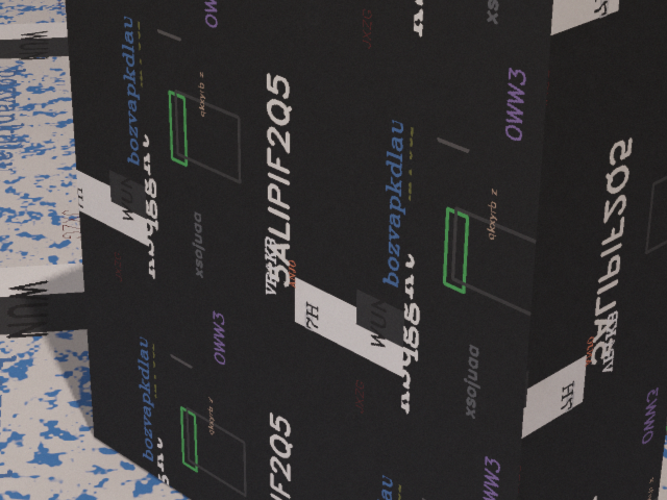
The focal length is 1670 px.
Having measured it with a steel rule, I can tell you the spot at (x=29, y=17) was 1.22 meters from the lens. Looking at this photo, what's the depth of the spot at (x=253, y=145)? 0.584 meters from the camera.
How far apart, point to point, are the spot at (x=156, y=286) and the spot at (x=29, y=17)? 0.613 meters
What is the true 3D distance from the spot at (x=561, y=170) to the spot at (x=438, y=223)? I get 0.049 meters.
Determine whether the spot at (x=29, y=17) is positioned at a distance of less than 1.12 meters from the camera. no
